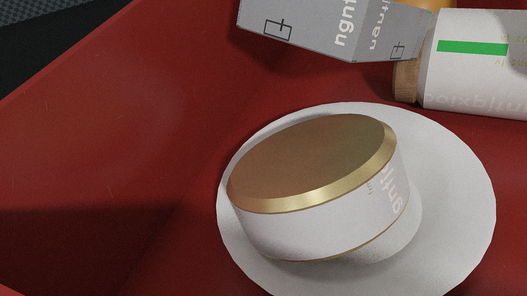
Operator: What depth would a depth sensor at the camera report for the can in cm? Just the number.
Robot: 15.7
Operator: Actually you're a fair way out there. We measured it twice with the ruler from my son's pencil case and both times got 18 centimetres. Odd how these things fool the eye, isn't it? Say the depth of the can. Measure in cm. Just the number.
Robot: 18
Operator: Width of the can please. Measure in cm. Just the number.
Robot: 8.8
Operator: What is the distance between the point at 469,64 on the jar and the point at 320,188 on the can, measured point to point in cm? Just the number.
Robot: 15
